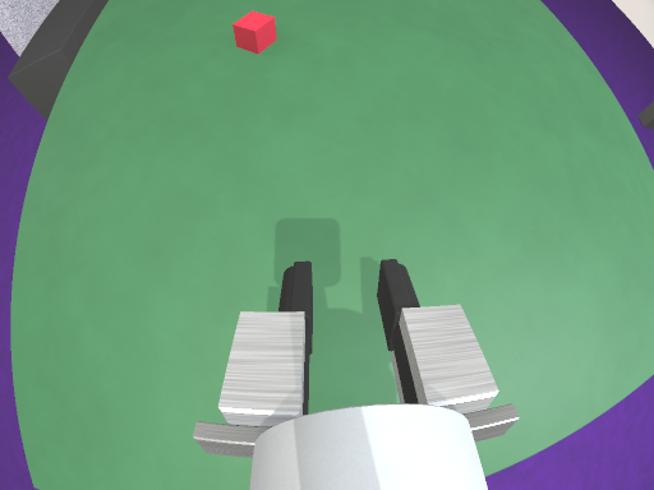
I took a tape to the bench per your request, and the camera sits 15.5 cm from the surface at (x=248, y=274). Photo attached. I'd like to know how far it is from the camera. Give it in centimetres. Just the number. 15.5
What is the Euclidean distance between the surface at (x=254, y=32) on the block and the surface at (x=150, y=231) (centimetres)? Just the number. 15.1
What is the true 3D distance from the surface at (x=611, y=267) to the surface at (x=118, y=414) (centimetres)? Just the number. 33.3
